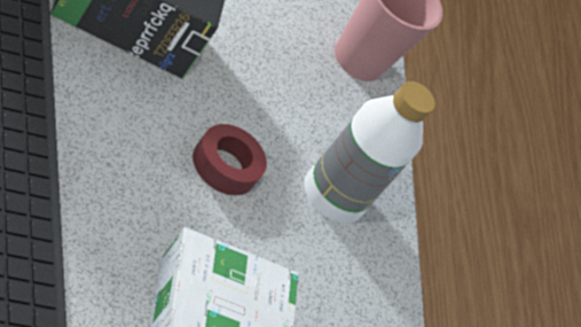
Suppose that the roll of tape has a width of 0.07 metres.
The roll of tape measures 0.07 metres across.
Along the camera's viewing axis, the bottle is 1.78 metres out.
